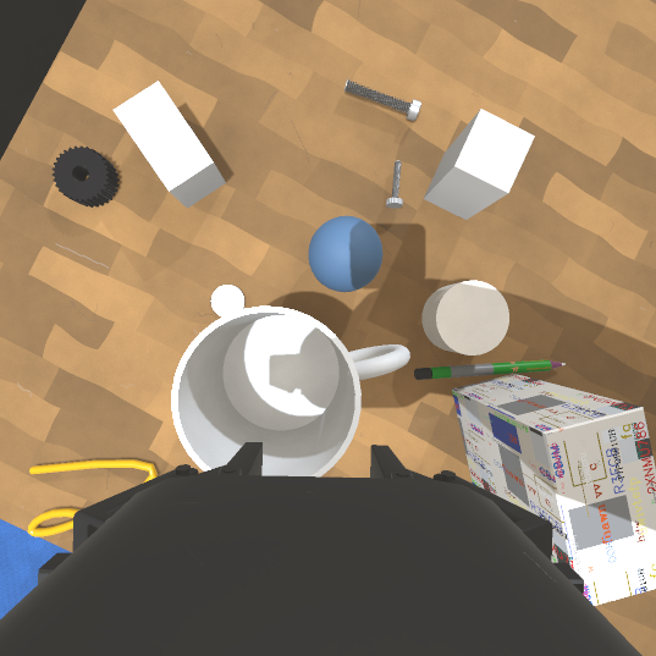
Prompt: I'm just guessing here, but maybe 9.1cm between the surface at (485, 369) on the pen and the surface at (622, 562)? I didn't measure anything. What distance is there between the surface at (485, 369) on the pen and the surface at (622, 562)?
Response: 12cm

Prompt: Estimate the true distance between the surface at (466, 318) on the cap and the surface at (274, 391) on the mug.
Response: 14.3cm

